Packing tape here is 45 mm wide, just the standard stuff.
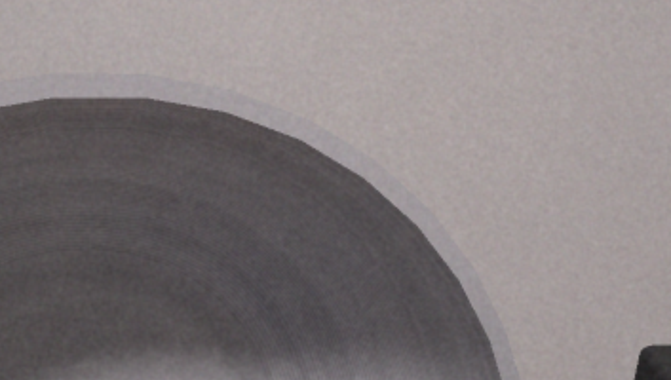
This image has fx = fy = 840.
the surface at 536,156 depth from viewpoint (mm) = 180
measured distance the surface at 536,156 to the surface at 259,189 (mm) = 71
